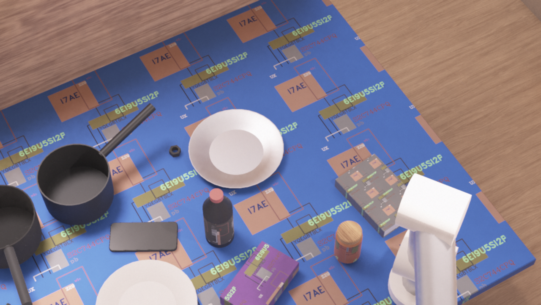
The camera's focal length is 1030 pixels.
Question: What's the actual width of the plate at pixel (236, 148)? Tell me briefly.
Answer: I'd estimate 0.23 m.

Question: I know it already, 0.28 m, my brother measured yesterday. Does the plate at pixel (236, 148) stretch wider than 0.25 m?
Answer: yes

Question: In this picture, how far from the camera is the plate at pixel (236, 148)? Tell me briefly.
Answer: The camera is 3.08 m from the plate at pixel (236, 148).

